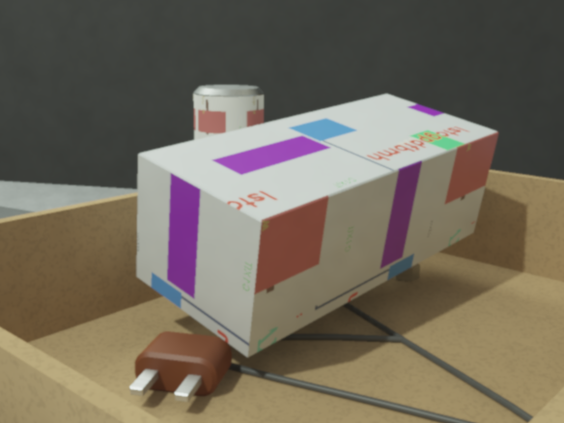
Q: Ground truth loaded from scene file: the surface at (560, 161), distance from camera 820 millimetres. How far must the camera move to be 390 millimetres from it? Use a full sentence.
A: That comes to 430 millimetres.
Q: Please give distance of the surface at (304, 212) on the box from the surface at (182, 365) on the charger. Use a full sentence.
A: The direct distance between the surface at (304, 212) on the box and the surface at (182, 365) on the charger works out to 93 millimetres.
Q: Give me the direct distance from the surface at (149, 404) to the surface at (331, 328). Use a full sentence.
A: Measured point to point, the surface at (149, 404) and the surface at (331, 328) are 127 millimetres apart.
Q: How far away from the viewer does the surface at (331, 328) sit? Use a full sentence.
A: The surface at (331, 328) has a depth from the camera of 411 millimetres.
